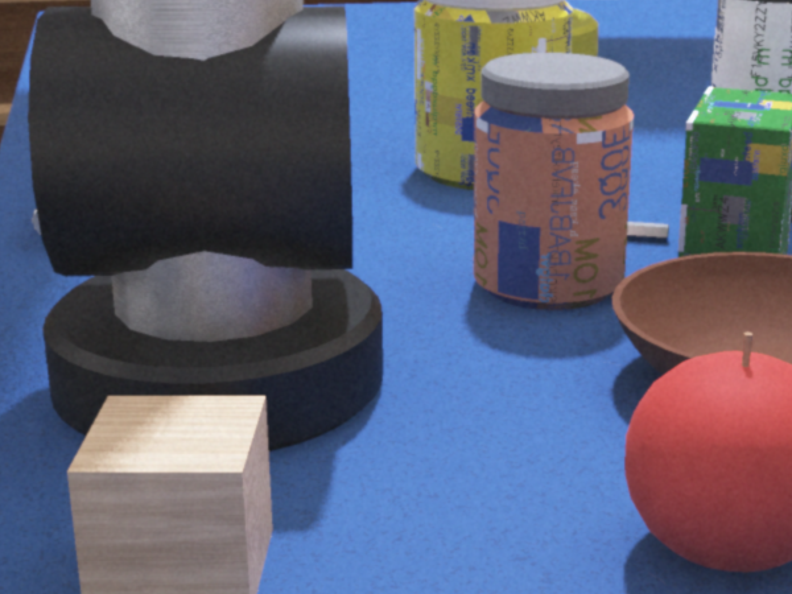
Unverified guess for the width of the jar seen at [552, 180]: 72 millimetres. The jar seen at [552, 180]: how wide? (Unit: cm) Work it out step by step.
Depth ≈ 60.8 cm
Edge pixels: (475, 177), (629, 185)
Apparent size = √((629 - 475)² + (185 - 177)²) = 154 px
Focal length ≈ 1410 px
Actual size = depth · apparent size / focal length = 60.8 · 154 / 1410 = 6.6 cm
